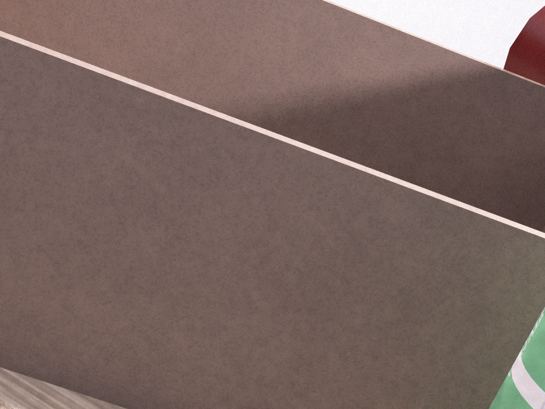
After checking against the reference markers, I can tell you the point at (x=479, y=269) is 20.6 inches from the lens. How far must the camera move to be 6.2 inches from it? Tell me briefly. Going by the figure you gave, it's 14.4 inches.
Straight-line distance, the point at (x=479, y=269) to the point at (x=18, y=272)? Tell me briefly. I get 8.4 inches.
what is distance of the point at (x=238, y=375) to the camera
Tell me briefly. The depth is 21.5 inches.
